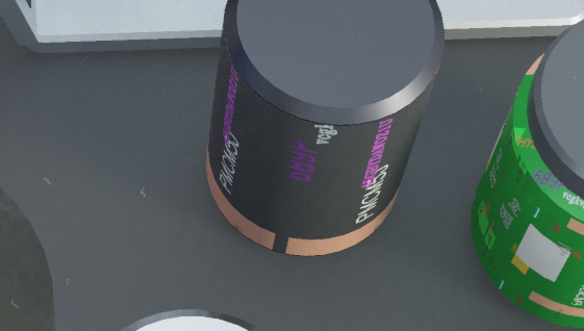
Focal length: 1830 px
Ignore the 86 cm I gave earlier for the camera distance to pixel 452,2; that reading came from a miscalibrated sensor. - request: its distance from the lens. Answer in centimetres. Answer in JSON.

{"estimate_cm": 73}

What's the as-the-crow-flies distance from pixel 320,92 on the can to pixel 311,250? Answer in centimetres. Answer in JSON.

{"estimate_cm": 10.1}

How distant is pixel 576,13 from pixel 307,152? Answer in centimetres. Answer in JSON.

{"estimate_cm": 17.5}

